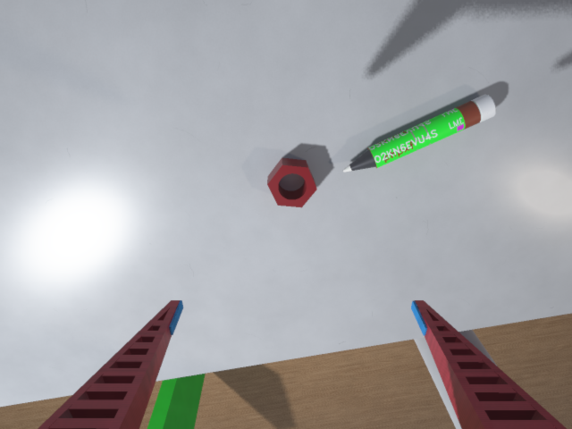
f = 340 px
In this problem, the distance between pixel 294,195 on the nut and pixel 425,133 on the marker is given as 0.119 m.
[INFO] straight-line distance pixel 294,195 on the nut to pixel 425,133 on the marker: 0.119 m
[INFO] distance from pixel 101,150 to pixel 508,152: 0.355 m
